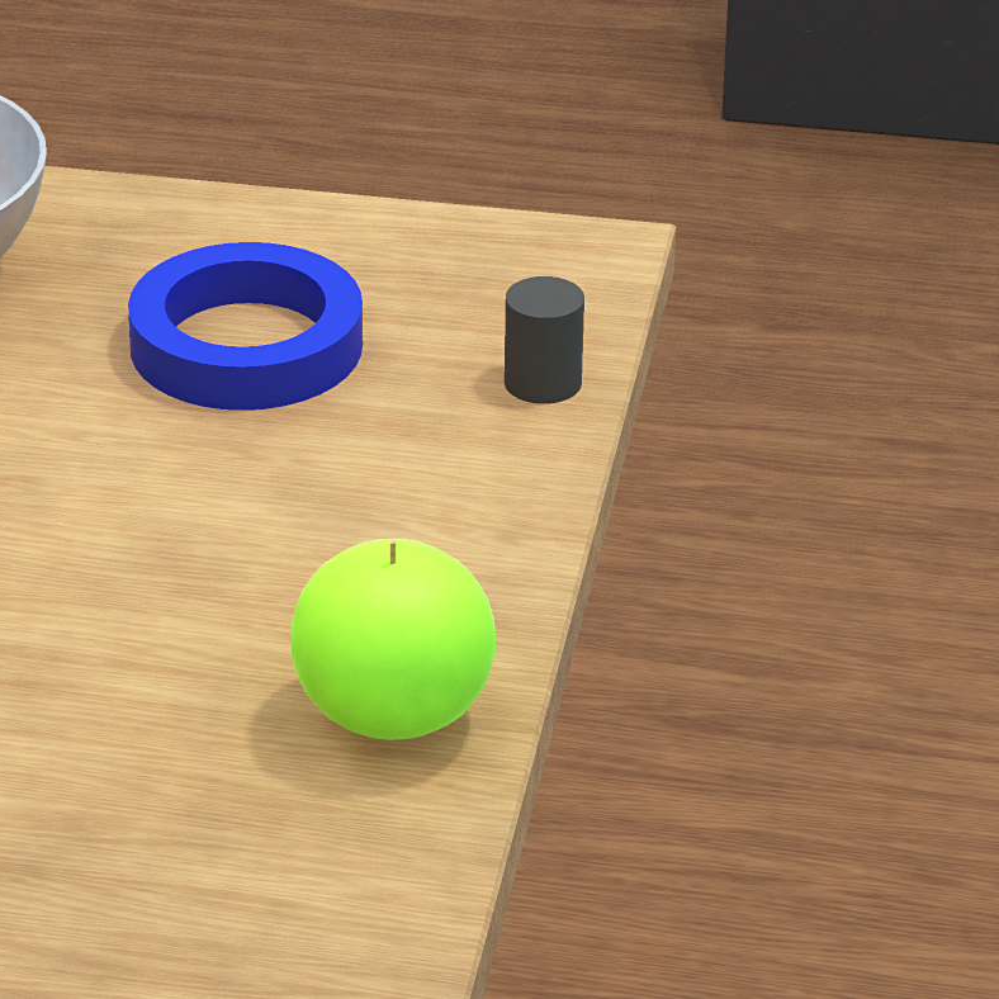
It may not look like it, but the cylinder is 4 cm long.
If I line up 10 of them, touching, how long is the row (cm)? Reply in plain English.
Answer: That comes to 40 cm.
